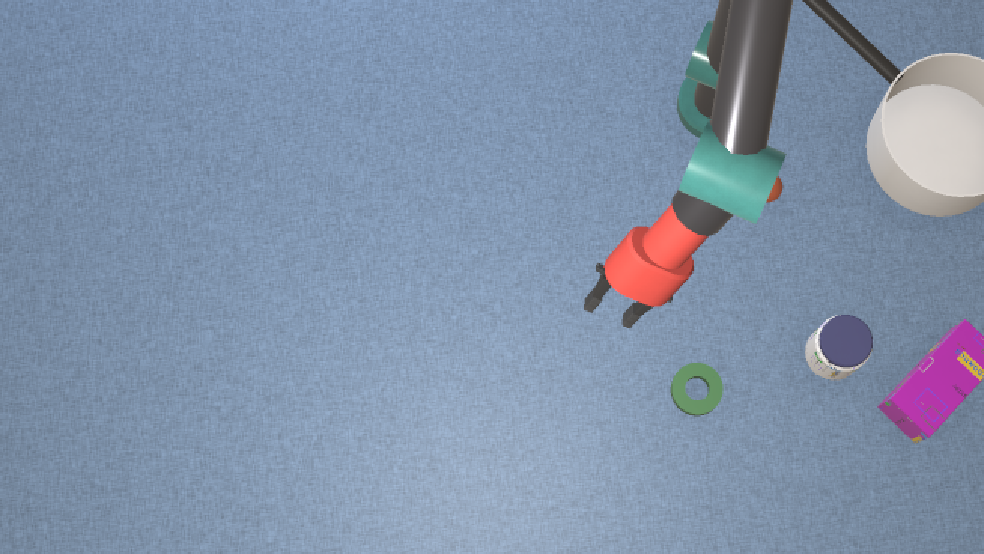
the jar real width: 0.07 m
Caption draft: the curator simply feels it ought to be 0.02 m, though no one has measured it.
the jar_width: 0.07 m
